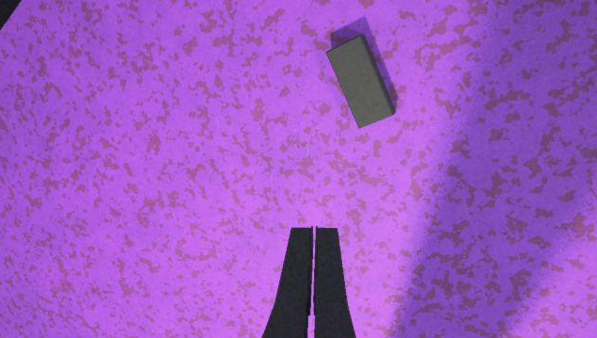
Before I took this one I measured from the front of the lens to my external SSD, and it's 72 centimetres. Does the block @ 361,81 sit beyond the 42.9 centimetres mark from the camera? No.
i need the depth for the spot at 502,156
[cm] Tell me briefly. The depth of the spot at 502,156 is 35.6 centimetres.
